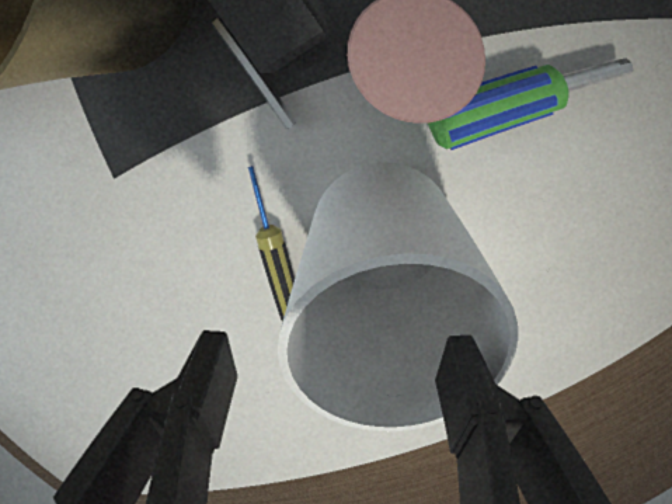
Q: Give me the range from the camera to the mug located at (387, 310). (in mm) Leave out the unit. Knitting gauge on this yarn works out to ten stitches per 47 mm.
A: 195
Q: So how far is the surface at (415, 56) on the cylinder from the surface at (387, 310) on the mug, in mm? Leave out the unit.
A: 136
